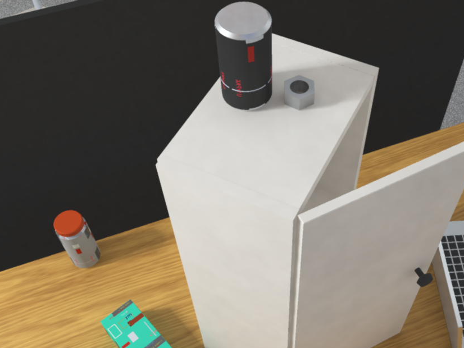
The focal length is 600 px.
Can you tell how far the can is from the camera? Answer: Roughly 68.9 cm.
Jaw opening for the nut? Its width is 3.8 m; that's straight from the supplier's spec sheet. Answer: It looks closer to 3.8 cm, so I'd double-check that 3.8 m.
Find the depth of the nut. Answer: Roughly 78.2 cm.
